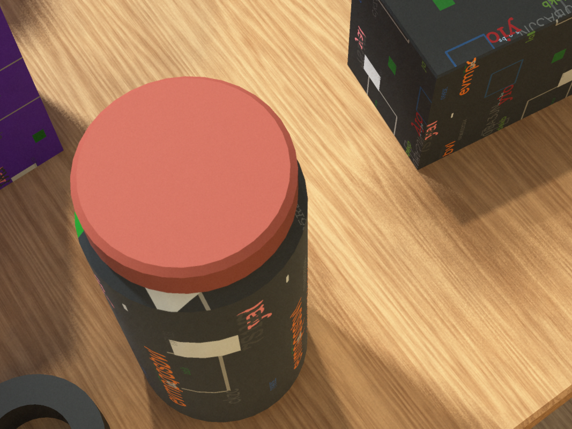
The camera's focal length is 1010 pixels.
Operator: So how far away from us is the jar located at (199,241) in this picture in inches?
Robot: 10.1 inches
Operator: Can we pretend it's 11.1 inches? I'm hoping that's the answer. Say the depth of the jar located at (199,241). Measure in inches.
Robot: 10.1 inches
